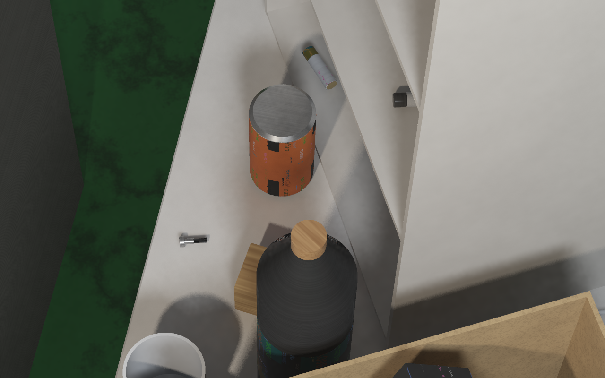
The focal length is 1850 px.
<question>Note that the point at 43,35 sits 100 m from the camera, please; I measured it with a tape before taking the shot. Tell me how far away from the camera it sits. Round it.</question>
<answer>About 2.5 m, going by the photo. Is 100 m a typo?</answer>
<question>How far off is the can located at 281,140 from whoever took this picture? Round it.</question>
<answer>1.8 m.</answer>
